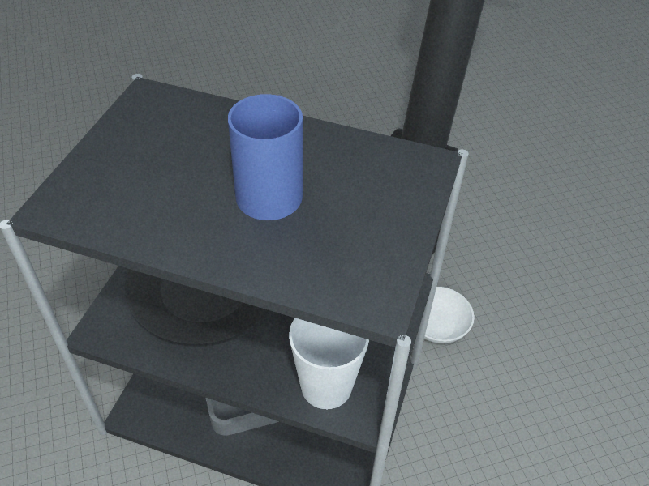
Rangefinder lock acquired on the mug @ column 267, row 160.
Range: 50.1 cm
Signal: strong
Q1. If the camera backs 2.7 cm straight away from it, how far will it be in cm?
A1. It works out to 52.8 cm.

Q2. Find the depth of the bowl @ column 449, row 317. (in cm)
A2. Depth: 91.9 cm.

